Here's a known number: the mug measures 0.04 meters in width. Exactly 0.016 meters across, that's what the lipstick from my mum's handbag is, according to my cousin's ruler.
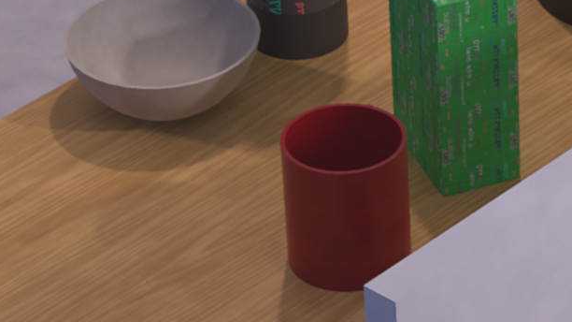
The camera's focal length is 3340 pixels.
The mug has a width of 0.04 meters.
